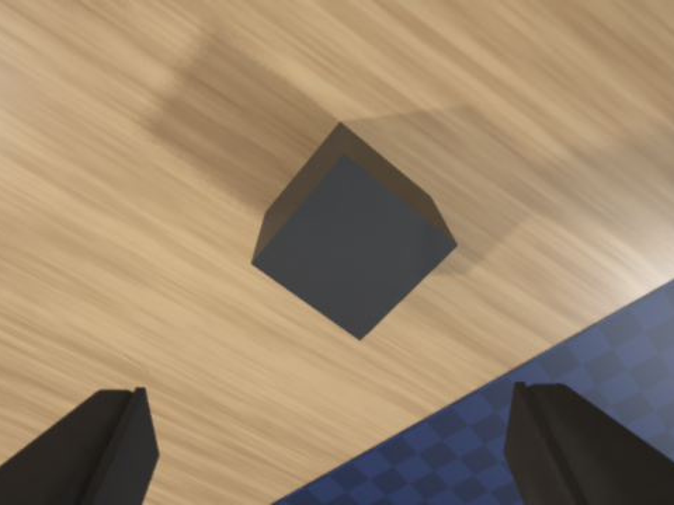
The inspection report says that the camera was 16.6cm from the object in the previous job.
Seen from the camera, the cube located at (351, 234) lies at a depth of 16.3cm.
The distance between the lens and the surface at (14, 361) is 23.4cm.
